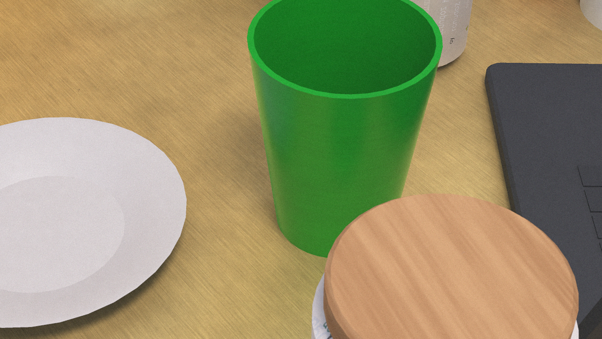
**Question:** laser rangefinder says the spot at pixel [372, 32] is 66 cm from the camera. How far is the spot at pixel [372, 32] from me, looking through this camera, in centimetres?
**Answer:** 66 cm

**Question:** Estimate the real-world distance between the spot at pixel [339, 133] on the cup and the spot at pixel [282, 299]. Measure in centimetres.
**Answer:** 12.5 cm

